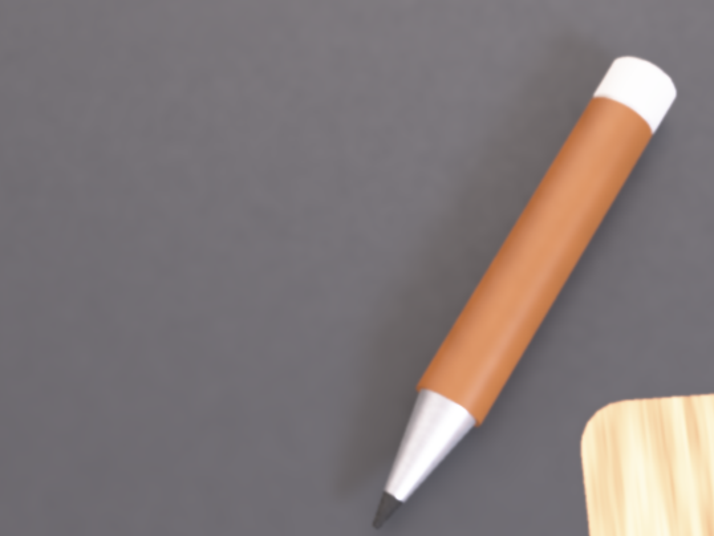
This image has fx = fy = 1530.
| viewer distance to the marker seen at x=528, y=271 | 0.355 m |
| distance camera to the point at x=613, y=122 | 0.365 m |
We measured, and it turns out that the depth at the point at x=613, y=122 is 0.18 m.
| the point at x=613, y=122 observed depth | 0.18 m |
